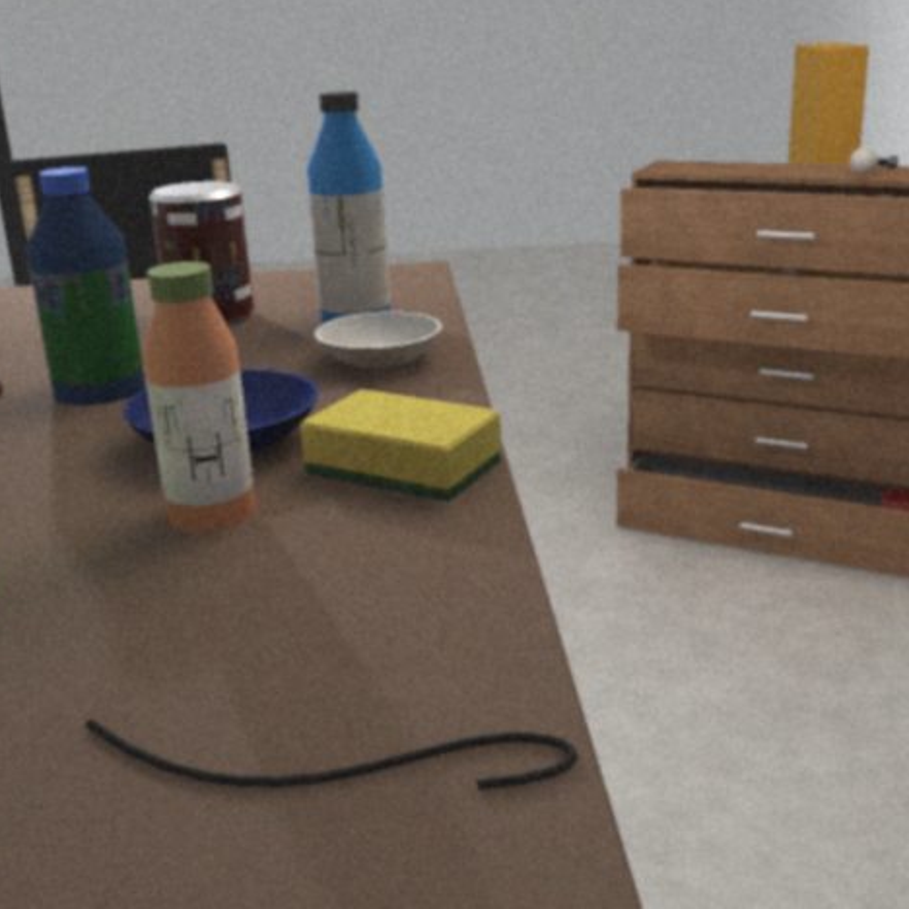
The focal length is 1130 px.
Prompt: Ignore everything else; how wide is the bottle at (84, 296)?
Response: 6.1 centimeters

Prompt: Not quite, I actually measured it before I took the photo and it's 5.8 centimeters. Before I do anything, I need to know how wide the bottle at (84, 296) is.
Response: 5.8 centimeters

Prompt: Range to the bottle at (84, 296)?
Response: 70.8 centimeters

